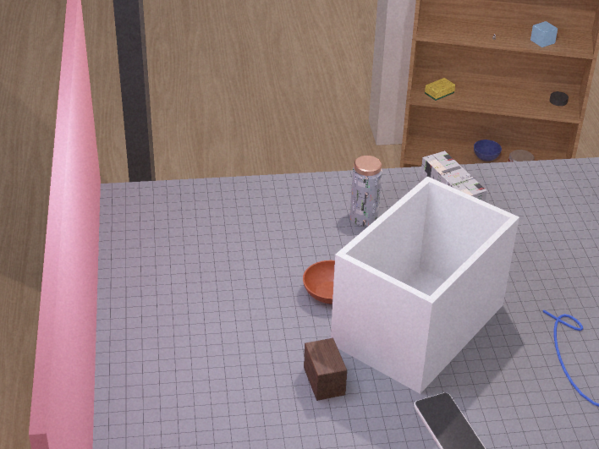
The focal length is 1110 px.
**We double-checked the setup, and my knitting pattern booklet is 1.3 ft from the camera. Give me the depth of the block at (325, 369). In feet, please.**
It's 6.3 ft away.

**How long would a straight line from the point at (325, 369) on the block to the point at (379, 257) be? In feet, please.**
Estimated: 0.8 ft.

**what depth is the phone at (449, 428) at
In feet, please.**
6.3 ft.

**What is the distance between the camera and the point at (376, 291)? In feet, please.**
That's 6.3 ft.

